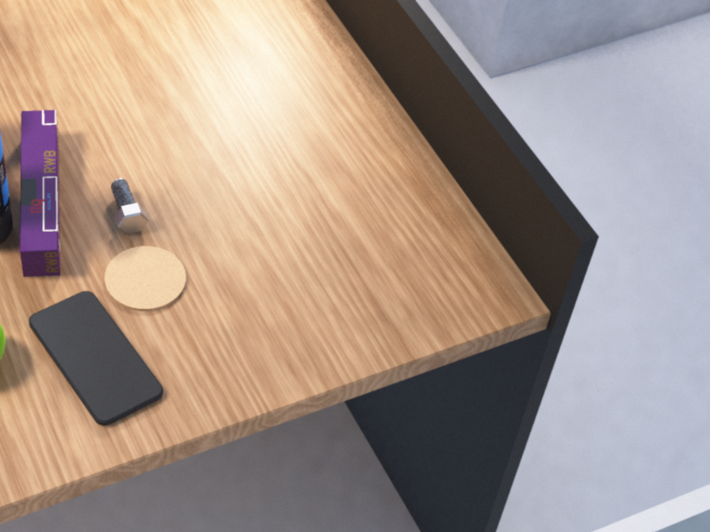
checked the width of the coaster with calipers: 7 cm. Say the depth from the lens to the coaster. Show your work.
Physical size ≈ 7.0 cm, as given
Opposite edges: (104, 278), (185, 278)
Apparent size = 185 - 104 = 81 px
Focal length ≈ 1450 px
Distance from the camera = focal length × physical size / apparent size = 1450 × 7.0 / 81 = 125.3 cm
